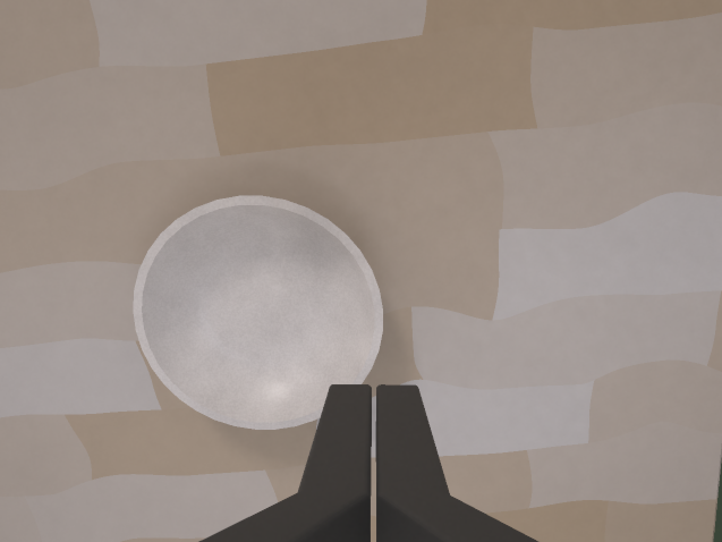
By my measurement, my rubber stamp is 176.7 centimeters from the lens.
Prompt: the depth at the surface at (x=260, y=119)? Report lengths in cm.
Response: 18.1 cm

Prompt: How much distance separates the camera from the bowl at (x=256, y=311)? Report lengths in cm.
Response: 19.6 cm

